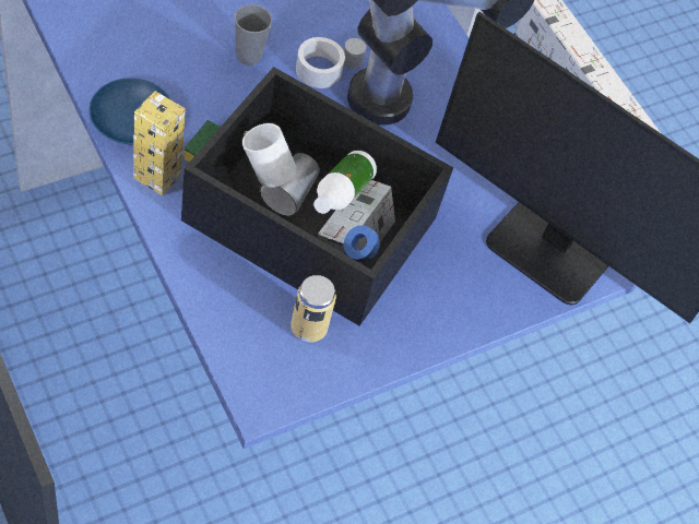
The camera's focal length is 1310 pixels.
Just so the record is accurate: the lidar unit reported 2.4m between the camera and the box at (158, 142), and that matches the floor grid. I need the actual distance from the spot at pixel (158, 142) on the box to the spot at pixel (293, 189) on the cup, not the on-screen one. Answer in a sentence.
It comes to 0.27m.
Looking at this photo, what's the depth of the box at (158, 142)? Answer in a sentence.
It's 2.4m, as stated.
